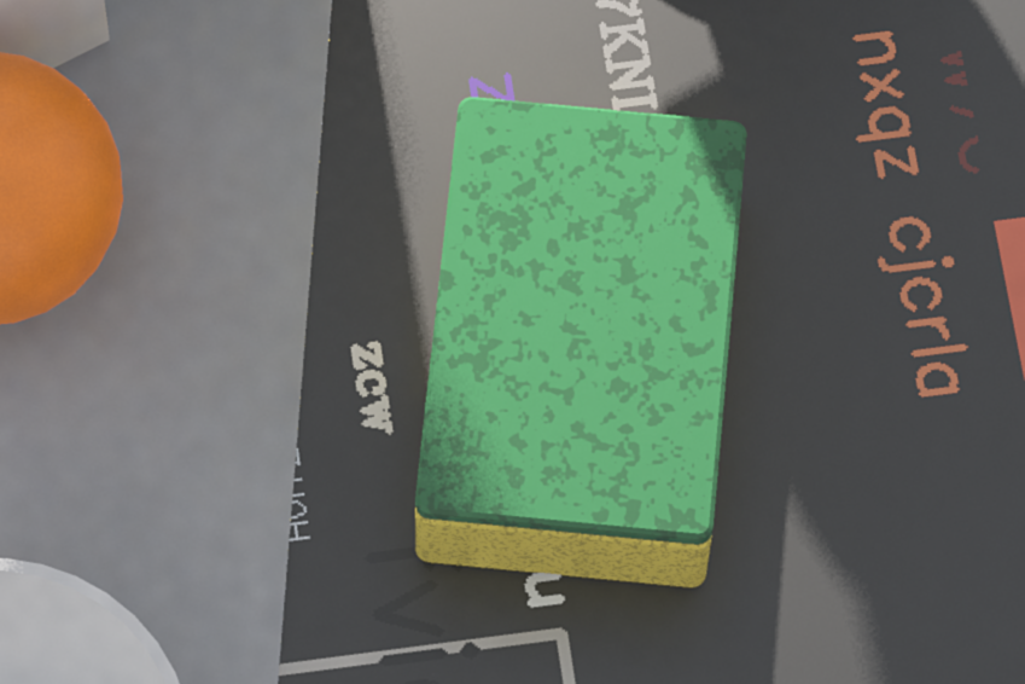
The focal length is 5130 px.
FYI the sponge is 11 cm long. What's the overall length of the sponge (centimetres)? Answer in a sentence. The longest visible dimension of the sponge is 11 cm.
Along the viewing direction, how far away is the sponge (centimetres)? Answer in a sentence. Along the camera's viewing axis, the sponge is 118.8 cm out.
